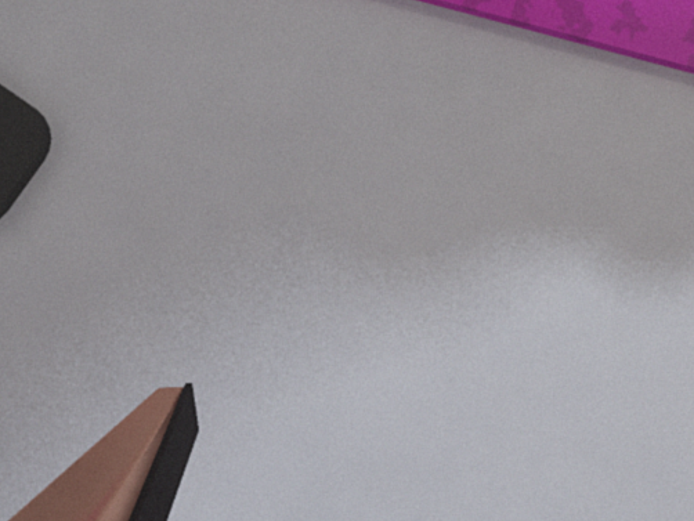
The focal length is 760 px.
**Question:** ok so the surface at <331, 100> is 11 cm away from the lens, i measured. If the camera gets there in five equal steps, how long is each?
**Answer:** That comes to 2.2 cm.

